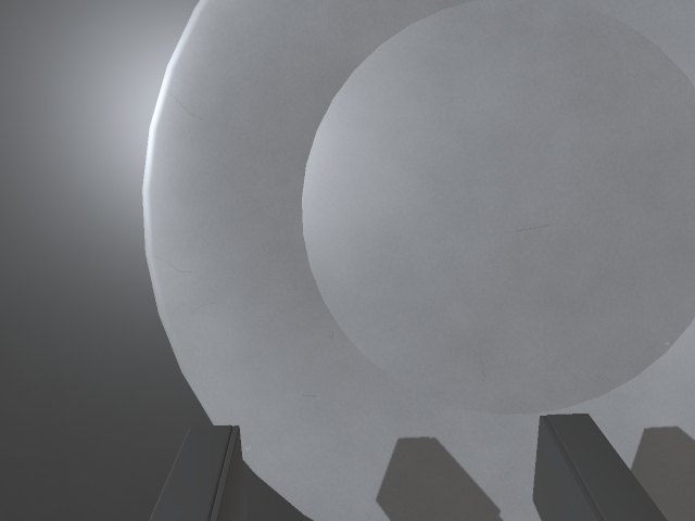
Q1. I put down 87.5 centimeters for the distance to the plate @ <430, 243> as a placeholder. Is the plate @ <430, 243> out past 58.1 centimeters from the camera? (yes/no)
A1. No

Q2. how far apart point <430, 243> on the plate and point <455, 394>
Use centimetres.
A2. 5.3

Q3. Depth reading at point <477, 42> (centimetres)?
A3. 21.6

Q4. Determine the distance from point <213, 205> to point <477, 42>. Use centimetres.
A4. 10.4

